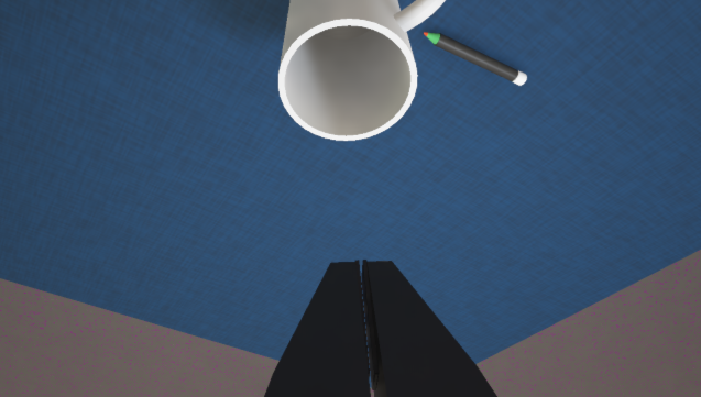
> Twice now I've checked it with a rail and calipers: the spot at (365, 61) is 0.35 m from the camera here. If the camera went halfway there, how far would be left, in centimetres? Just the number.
17.5
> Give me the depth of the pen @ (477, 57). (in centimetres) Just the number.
39.6
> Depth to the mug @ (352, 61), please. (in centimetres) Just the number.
35.7
